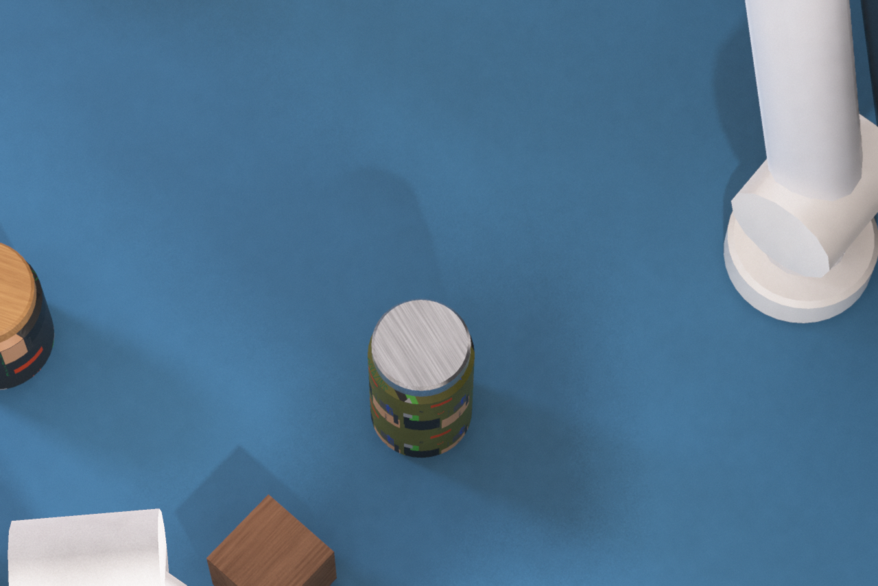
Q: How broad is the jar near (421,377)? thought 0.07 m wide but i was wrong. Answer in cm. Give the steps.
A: Distance ≈ 186.1 cm
Endpoints: (369, 378), (473, 378)
Span in the image = 473 - 369 = 104 px
Focal length ≈ 2790 px
Actual span = distance × span in the image / focal length = 186.1 × 104 / 2790 = 6.9 cm
